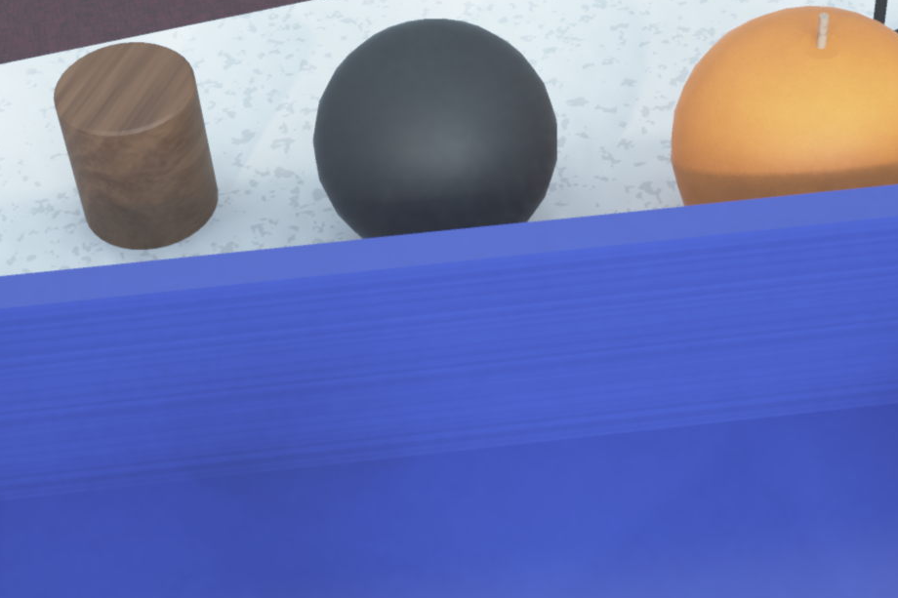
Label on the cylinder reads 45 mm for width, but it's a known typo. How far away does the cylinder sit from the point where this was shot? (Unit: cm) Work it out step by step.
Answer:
True size ≈ 3.9 cm
Endpoints: (70, 162), (205, 129)
Apparent size = √((205 − 70)² + (162 − 129)²) = 139 px
Focal length ≈ 1950 px
Depth = focal length × true size ÷ apparent size = 1950 × 3.9 ÷ 139 = 54.7 cm
